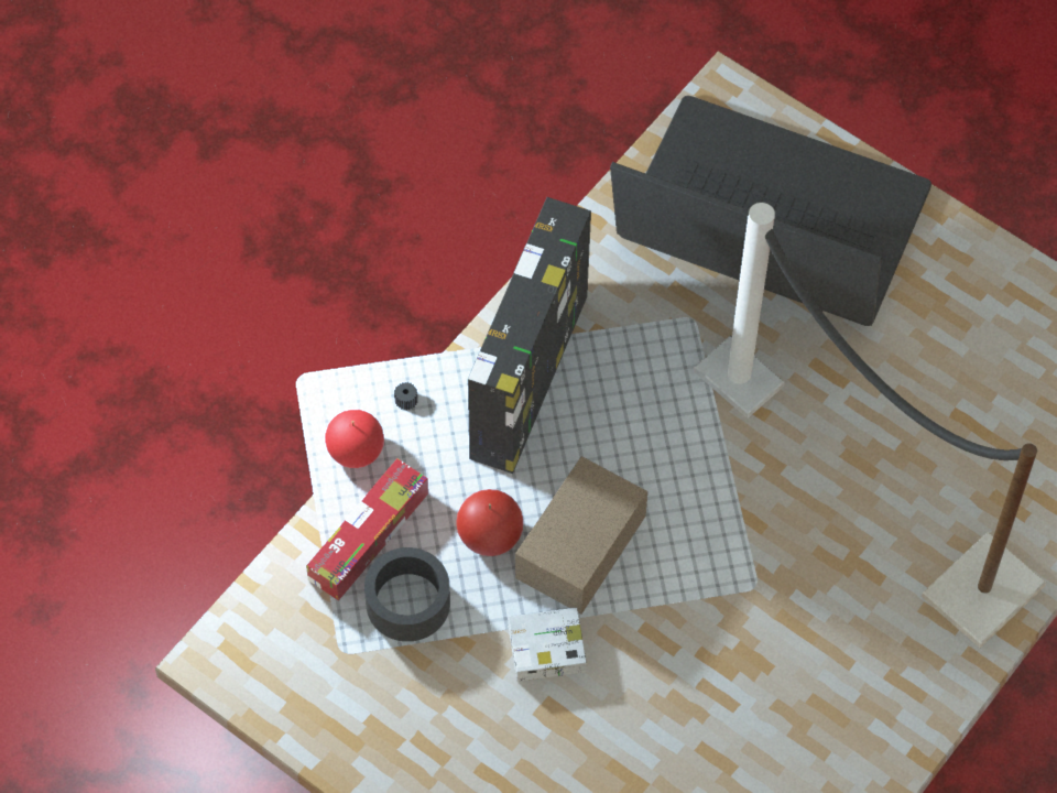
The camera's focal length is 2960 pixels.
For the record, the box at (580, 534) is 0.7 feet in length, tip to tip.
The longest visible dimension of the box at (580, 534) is 0.7 feet.
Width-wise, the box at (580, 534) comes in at 0.4 feet.
